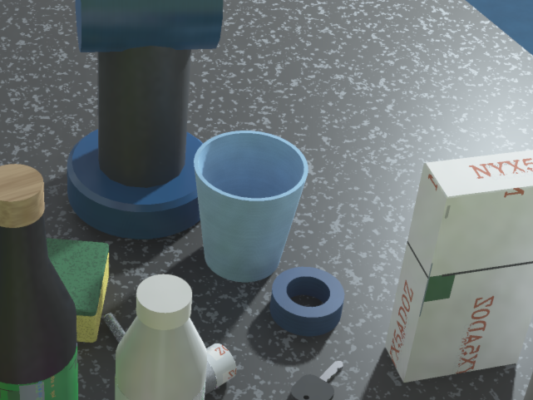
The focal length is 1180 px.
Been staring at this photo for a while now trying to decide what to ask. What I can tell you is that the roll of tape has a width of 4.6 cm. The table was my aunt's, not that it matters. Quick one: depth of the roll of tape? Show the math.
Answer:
Actual span = 4.6 cm (from the question)
Opposite edges: (271, 297), (342, 305)
Apparent span = sqrt((342 - 271)**2 + (305 - 297)**2) = 71 px
Distance from the camera = focal length * actual span / apparent span = 1180 * 4.6 / 71 = 76.5 cm
